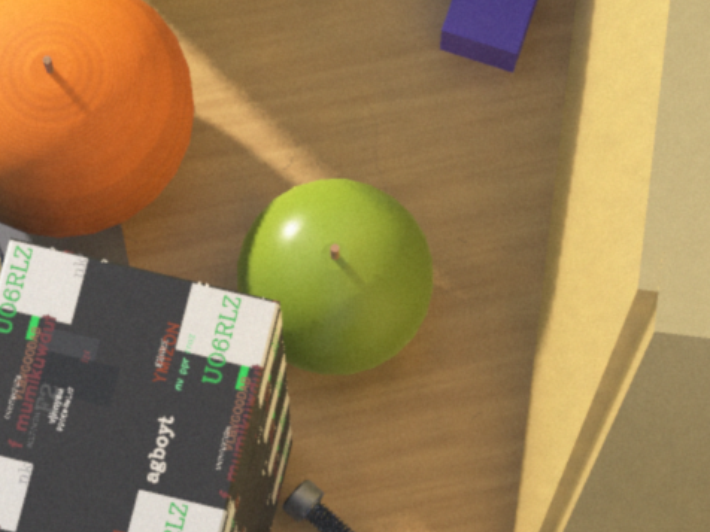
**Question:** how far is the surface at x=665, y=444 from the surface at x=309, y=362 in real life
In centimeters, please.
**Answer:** Approximately 34.2 centimeters.

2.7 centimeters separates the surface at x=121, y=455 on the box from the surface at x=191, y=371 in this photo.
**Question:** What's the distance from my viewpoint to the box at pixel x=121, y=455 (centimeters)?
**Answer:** That's 79.5 centimeters.

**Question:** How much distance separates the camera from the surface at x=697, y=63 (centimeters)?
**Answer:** The camera is 55.4 centimeters from the surface at x=697, y=63.

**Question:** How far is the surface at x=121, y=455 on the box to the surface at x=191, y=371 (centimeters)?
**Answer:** It comes to 2.7 centimeters.

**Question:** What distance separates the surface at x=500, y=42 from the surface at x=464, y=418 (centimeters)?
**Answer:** Straight line: 11.8 centimeters.

